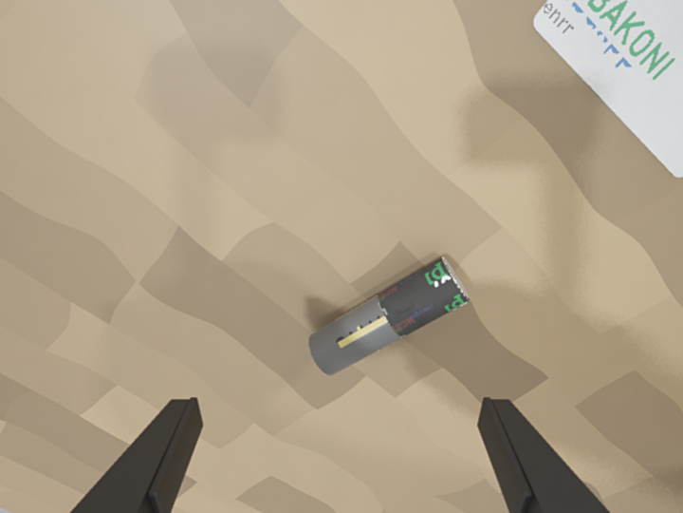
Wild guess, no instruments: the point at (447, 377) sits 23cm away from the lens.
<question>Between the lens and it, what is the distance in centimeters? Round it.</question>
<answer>20</answer>
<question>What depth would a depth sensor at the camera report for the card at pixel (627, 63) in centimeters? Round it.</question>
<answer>13</answer>
